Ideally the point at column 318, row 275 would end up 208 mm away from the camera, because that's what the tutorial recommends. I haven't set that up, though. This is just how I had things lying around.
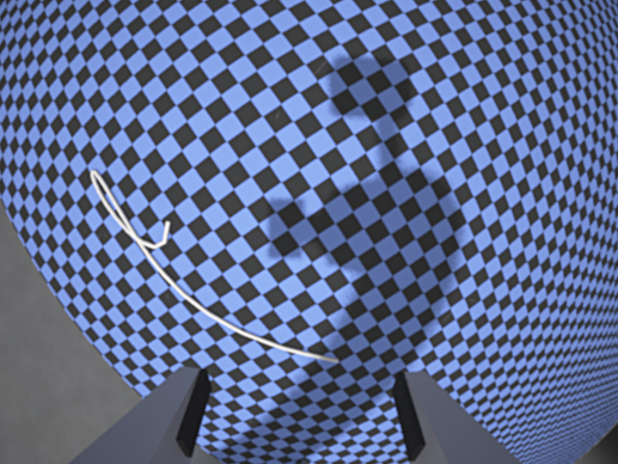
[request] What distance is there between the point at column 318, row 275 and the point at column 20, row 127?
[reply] 295 mm.
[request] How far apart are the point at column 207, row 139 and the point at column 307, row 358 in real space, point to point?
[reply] 182 mm.
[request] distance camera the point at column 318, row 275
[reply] 212 mm.
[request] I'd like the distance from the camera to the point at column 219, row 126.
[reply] 184 mm.
